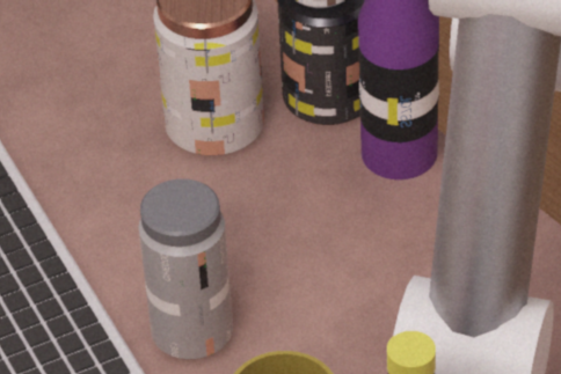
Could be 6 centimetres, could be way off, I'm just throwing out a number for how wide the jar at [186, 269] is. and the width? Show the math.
Depth ≈ 179.1 cm
Edge pixels: (144, 272), (227, 264)
Apparent span = sqrt((227 - 144)^2 + (272 - 264)^2) = 83 px
Focal length ≈ 2550 px
Actual span = depth * apparent span / focal length = 179.1 * 83 / 2550 = 5.8 cm
